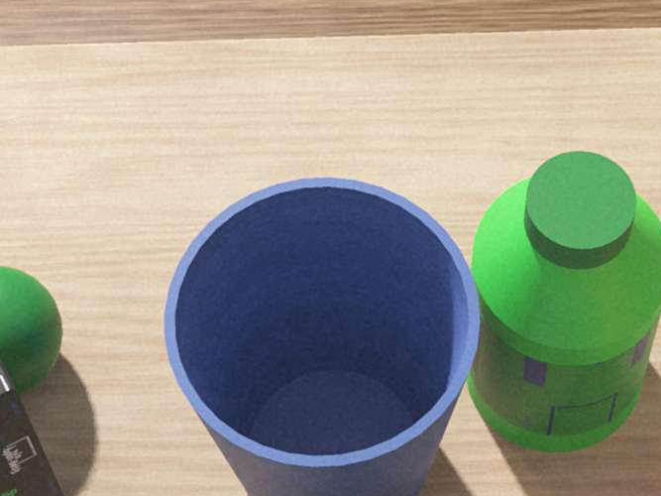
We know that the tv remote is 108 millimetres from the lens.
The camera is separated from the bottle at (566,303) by 576 millimetres.
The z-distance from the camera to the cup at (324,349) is 658 millimetres.
